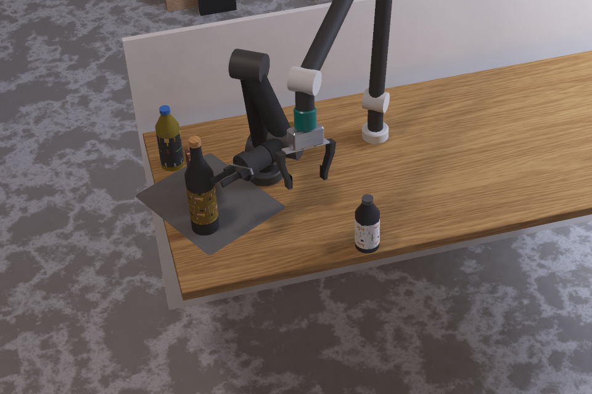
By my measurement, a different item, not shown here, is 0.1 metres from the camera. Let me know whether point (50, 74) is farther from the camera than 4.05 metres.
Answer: yep
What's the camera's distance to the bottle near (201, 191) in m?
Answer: 2.78 metres or so.
